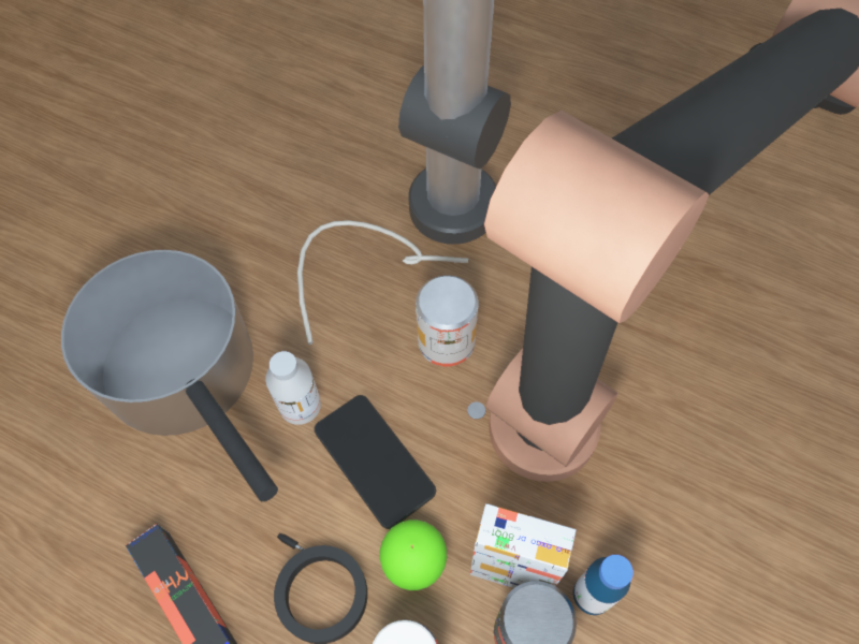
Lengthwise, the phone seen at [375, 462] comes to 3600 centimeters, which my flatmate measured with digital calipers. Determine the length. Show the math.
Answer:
3600 centimeters can't be right, so I'll go by the picture.
Distance from the camera ≈ 93.9 cm
Edges: (337, 408), (412, 512)
Size in pixels = √((412 - 337)² + (512 - 408)²) = 128 px
Focal length ≈ 790 px
Physical size = distance from the camera · size in pixels / focal length = 93.9 · 128 / 790 = 15.2 cm
